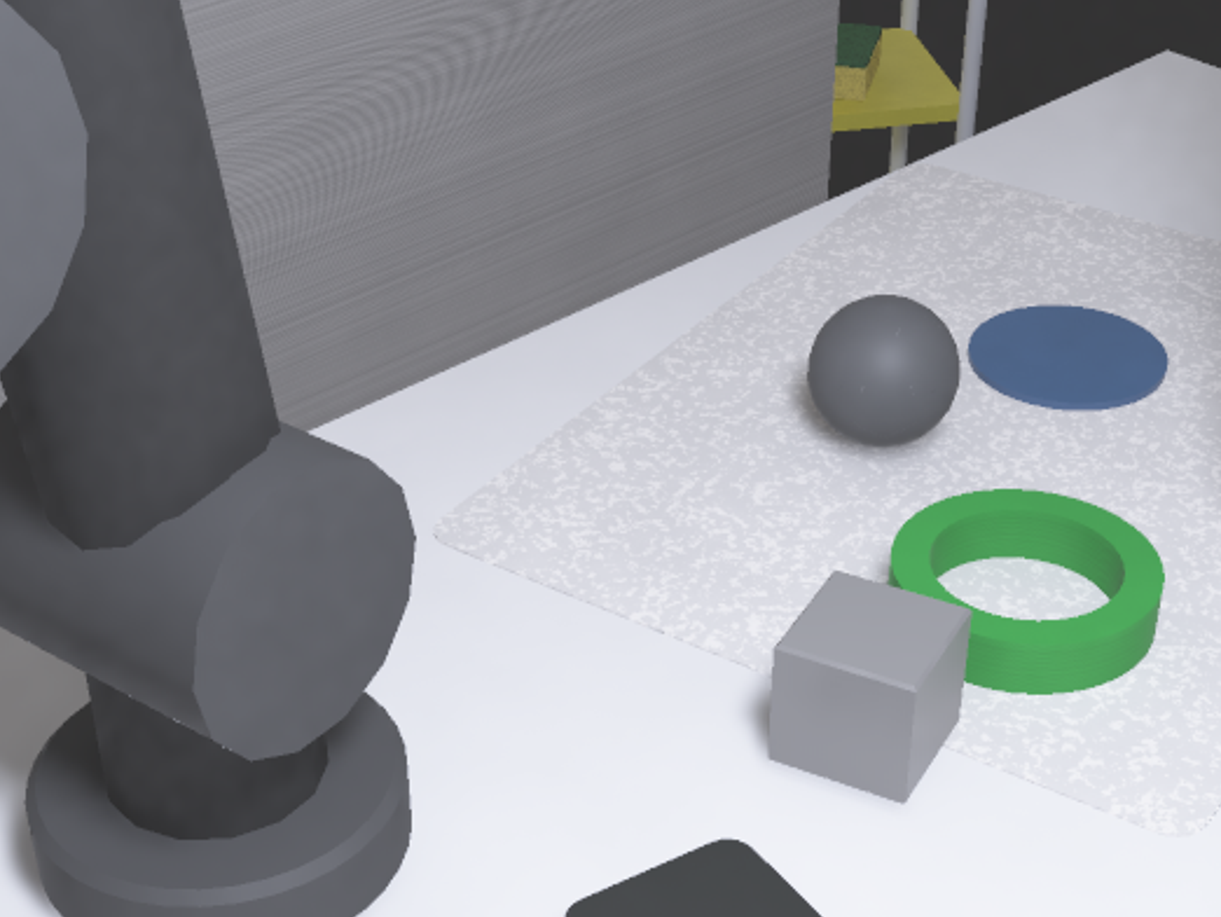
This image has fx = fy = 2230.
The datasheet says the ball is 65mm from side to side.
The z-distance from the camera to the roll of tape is 916mm.
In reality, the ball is 65mm wide.
